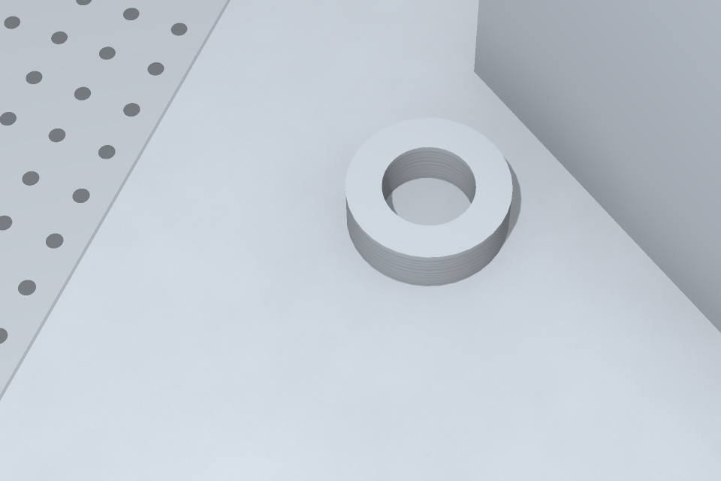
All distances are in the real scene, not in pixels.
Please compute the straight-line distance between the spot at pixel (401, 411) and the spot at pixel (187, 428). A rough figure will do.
roughly 3 inches
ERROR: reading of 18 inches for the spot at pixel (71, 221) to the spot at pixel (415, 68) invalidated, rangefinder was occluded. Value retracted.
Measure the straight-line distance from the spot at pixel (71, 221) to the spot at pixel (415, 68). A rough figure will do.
roughly 37 inches
